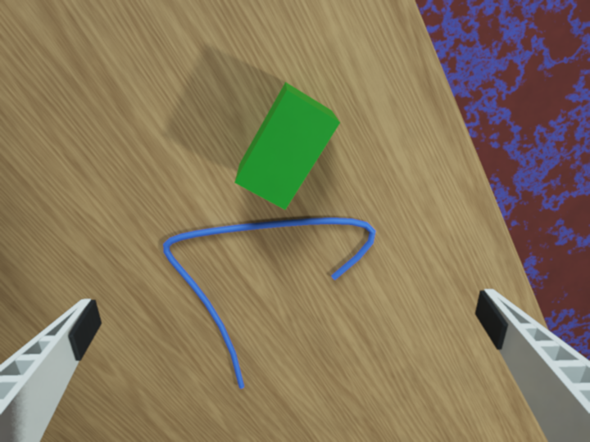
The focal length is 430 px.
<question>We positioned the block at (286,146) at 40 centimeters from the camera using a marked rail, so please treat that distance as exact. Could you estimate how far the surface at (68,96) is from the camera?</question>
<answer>43.7 centimeters.</answer>
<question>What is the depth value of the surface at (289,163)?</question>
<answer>Depth: 40.6 centimeters.</answer>
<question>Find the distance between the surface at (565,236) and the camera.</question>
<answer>164.7 centimeters.</answer>
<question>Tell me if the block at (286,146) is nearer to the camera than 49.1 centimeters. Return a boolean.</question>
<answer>true</answer>
